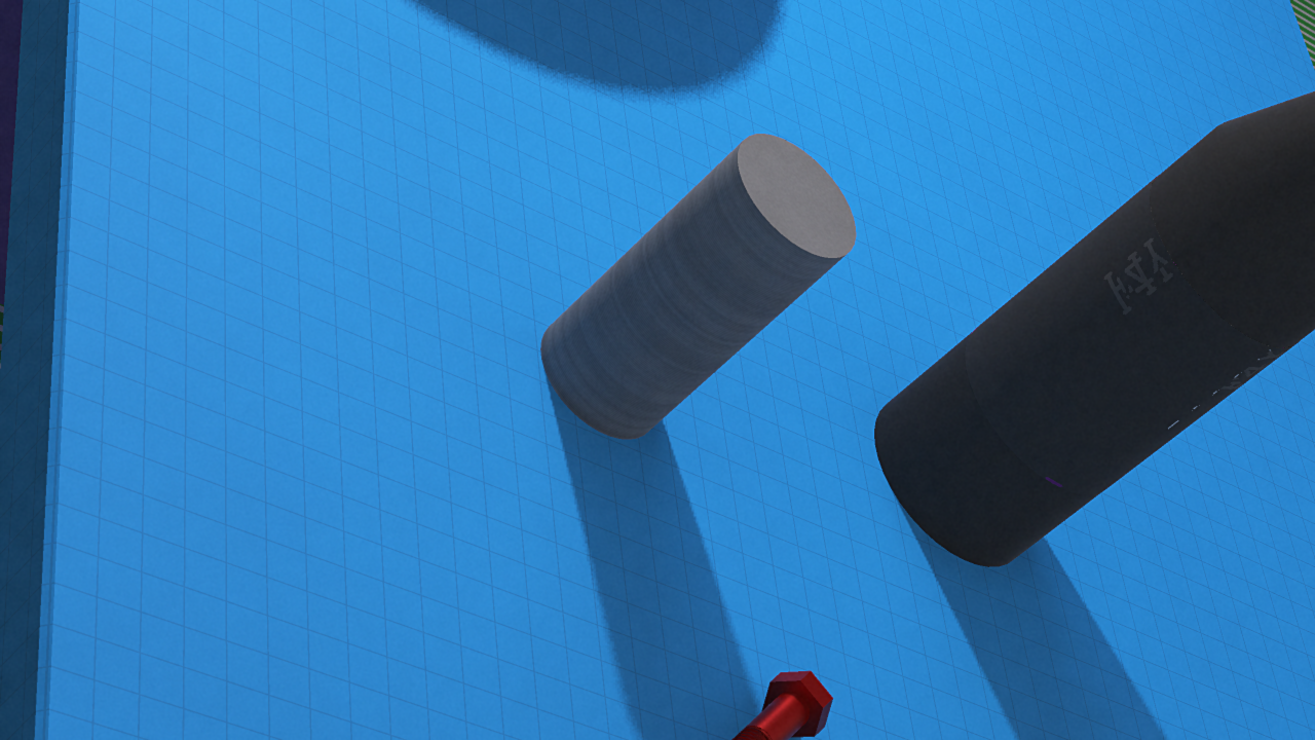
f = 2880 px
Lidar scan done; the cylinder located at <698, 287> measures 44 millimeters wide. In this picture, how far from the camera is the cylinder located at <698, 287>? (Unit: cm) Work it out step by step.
Real size = 4.4 cm (given)
Opposite edges: (644, 234), (747, 342)
Size in pixels = √((747 - 644)² + (342 - 234)²) = 149 px
Depth = focal length × real size / size in pixels = 2880 × 4.4 / 149 = 85.0 cm
